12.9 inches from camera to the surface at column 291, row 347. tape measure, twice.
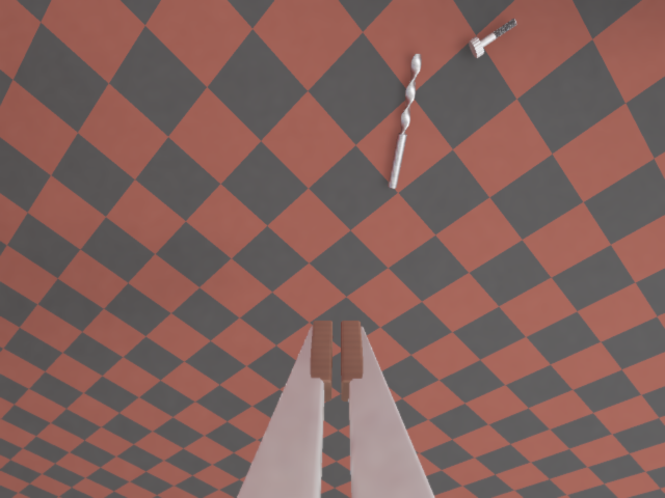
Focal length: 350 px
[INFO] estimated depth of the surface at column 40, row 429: 16.9 inches
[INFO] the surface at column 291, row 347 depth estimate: 12.9 inches
